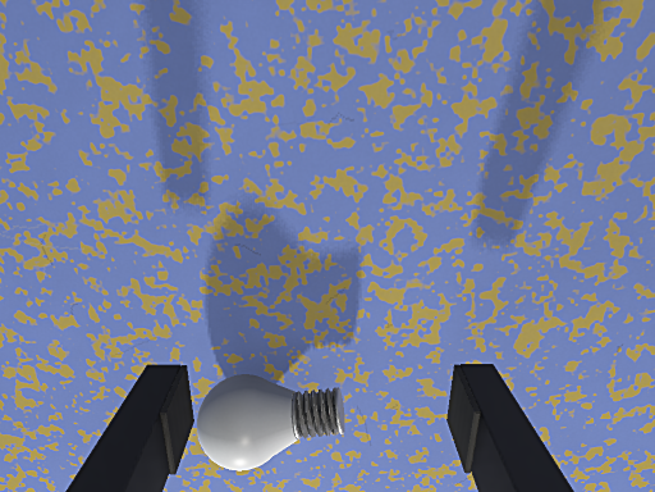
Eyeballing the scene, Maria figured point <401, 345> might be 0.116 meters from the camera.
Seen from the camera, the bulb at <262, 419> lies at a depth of 0.112 meters.
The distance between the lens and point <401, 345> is 0.124 meters.
